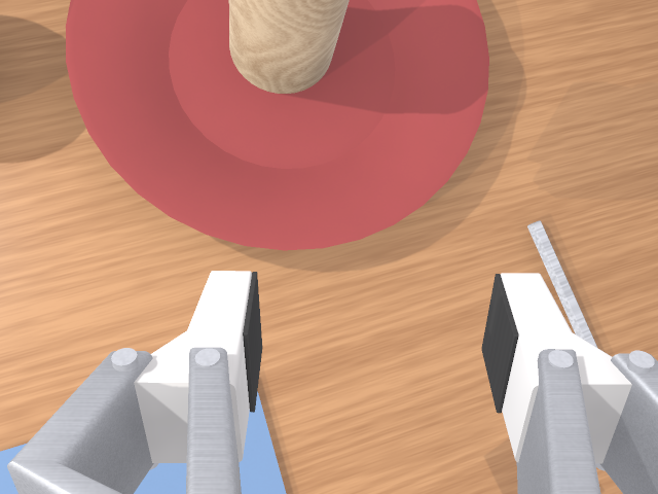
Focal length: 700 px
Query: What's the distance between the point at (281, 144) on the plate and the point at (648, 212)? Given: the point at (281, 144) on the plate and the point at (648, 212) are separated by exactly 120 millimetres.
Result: 120 millimetres
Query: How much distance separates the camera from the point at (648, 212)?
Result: 224 millimetres
